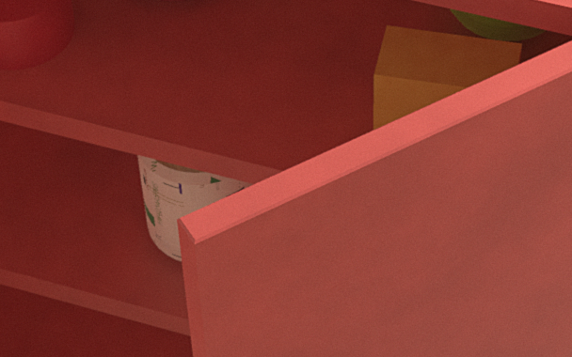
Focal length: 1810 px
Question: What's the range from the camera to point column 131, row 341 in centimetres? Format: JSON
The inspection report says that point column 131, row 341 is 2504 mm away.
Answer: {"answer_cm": 250.4}

